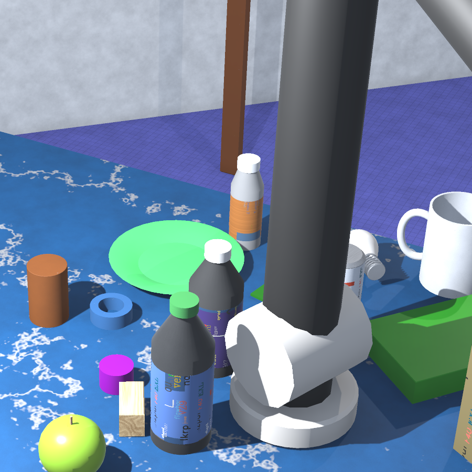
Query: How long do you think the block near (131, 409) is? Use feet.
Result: It measures roughly 0.2 ft.
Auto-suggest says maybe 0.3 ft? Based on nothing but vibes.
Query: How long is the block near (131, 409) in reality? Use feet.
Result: 0.2 ft or so.
